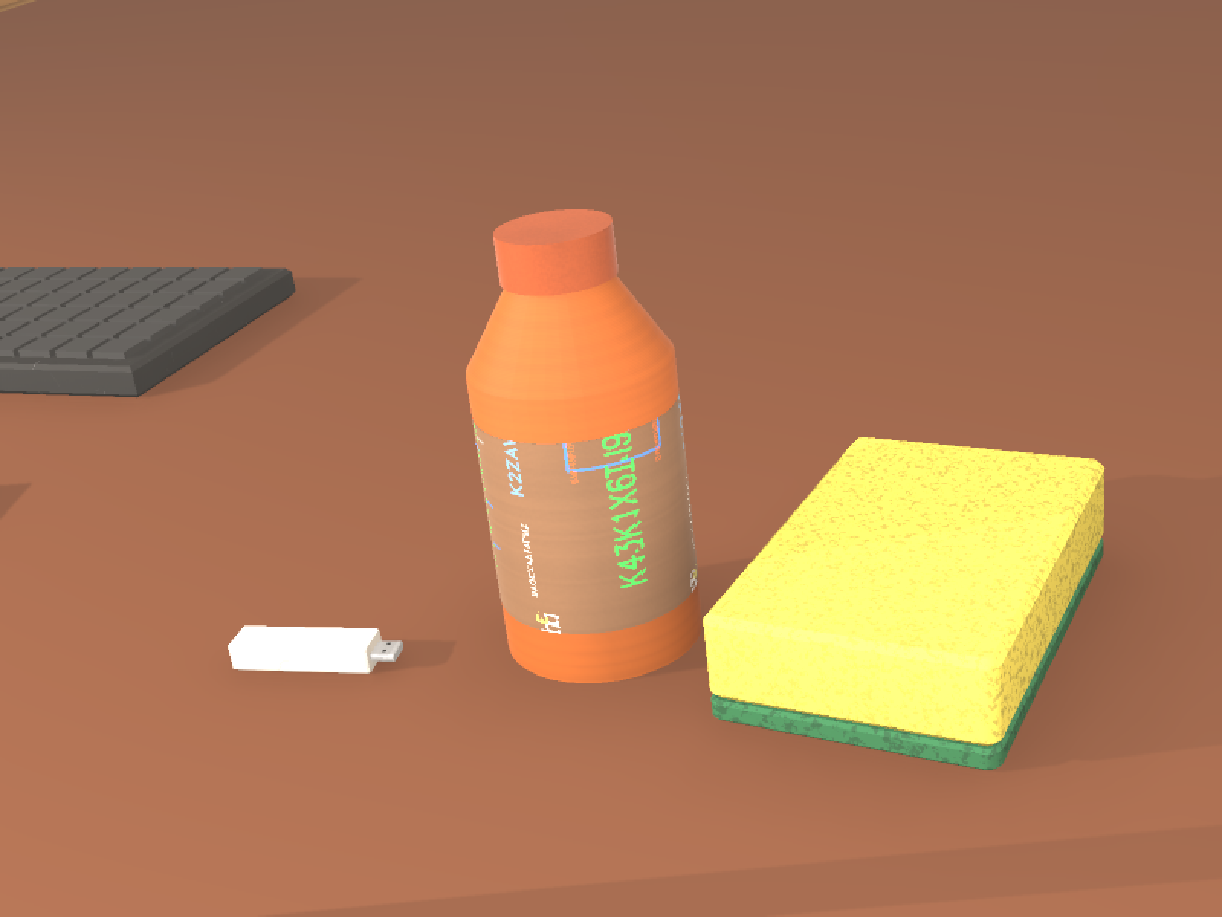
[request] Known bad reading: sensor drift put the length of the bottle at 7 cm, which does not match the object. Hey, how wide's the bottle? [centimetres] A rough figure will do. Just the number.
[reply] 5
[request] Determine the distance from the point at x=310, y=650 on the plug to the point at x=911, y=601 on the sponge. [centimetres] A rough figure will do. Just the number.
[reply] 16
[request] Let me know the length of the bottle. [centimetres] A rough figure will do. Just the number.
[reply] 12
